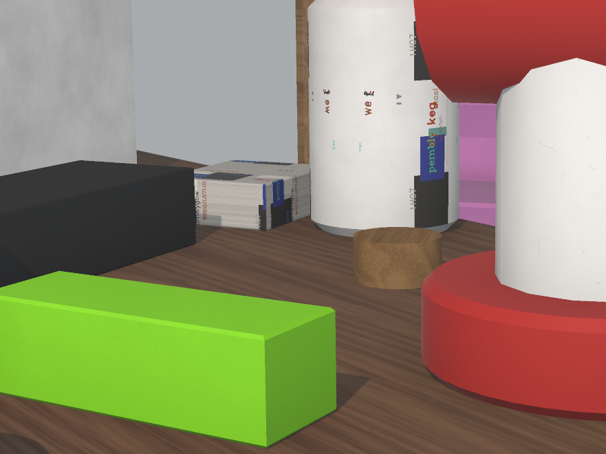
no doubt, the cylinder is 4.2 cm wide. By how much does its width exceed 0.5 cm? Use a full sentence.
That would be 3.7 cm.

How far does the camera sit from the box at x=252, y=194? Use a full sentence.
The range from the camera to the box at x=252, y=194 is 80 cm.

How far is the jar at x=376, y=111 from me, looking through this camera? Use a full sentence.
The jar at x=376, y=111 sits 75.3 cm from the camera.

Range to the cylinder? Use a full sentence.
The depth of the cylinder is 64.4 cm.

